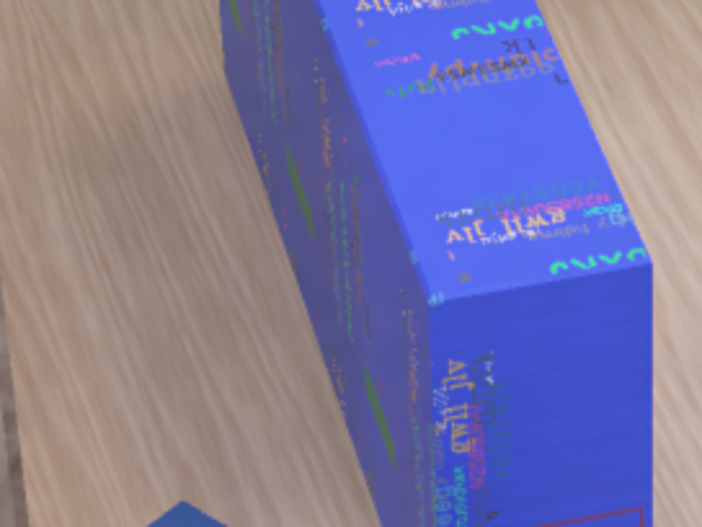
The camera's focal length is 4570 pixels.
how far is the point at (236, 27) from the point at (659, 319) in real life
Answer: 4 inches.
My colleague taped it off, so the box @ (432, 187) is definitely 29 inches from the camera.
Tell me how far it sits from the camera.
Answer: 29 inches.
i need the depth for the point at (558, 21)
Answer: 36.4 inches.
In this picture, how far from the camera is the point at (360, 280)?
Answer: 30.8 inches.
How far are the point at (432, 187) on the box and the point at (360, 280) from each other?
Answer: 1.9 inches.
